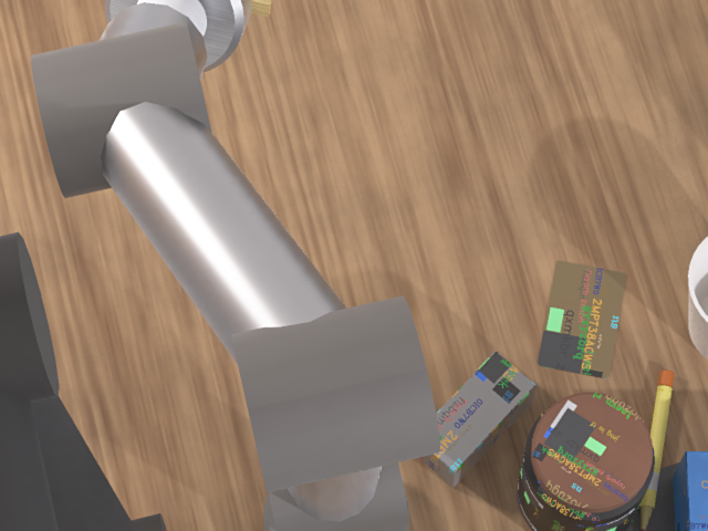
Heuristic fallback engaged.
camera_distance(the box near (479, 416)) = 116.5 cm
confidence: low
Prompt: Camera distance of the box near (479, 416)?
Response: 142 cm

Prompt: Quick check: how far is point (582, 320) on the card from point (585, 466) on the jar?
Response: 19.1 cm

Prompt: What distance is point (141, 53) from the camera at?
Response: 105.3 cm

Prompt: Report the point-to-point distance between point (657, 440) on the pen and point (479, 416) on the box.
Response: 13.5 cm

